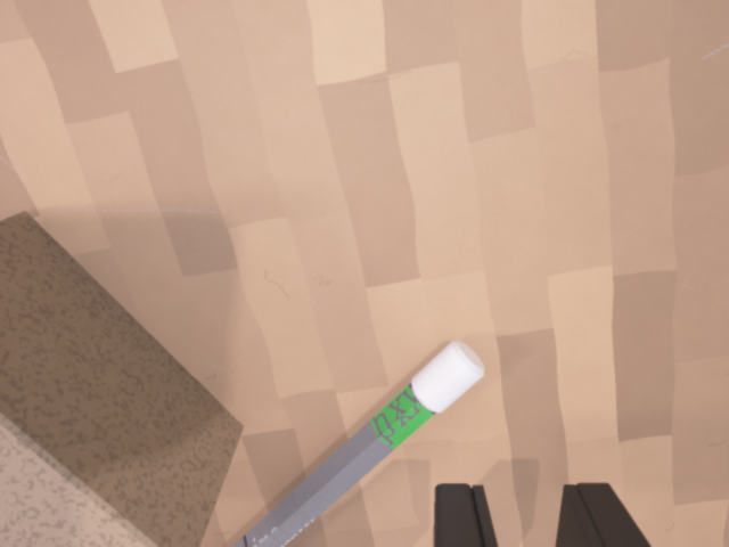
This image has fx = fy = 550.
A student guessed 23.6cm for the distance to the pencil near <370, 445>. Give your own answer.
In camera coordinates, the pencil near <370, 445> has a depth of 12.2cm.
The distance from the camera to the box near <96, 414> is 9.7cm.
